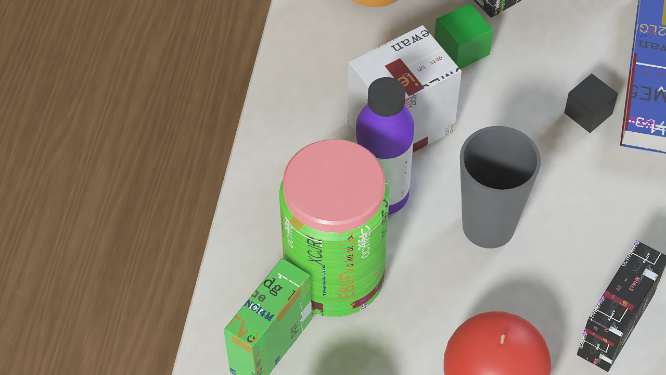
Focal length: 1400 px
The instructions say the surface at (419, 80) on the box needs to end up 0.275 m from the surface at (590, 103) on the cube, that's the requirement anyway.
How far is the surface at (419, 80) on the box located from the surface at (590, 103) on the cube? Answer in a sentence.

Taking depth into account, the surface at (419, 80) on the box and the surface at (590, 103) on the cube are 0.169 m apart.

